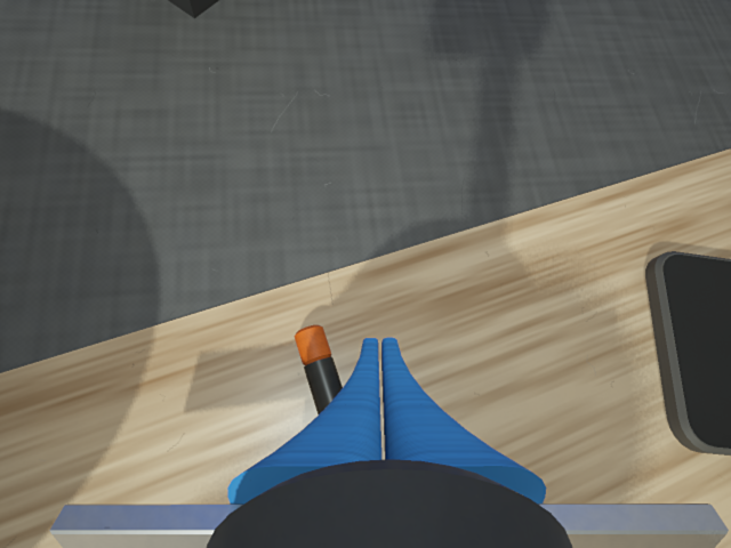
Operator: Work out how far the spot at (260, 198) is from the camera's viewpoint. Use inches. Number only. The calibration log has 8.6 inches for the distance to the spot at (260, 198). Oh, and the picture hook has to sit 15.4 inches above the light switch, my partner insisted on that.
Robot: 8.6
